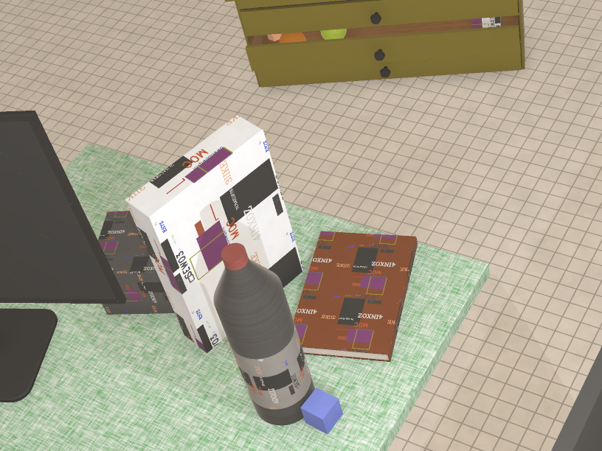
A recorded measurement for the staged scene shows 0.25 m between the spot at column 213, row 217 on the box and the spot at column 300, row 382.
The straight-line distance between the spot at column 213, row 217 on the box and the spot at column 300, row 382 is 0.25 m.
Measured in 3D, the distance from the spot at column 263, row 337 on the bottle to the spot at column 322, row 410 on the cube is 0.16 m.
